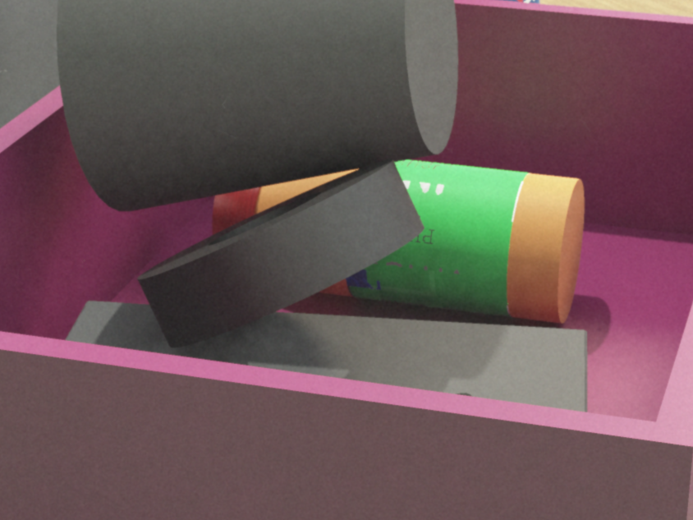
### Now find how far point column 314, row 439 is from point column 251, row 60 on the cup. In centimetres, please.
14

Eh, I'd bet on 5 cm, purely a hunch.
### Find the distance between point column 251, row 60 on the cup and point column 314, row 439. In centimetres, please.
14

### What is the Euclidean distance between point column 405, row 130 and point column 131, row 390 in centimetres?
13

